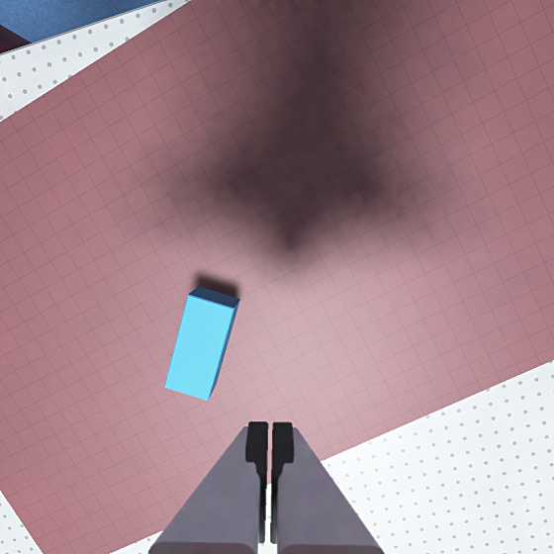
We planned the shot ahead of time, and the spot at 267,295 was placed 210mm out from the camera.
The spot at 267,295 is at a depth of 210mm.
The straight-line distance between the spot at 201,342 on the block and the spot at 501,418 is 159mm.
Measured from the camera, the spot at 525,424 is 215mm away.
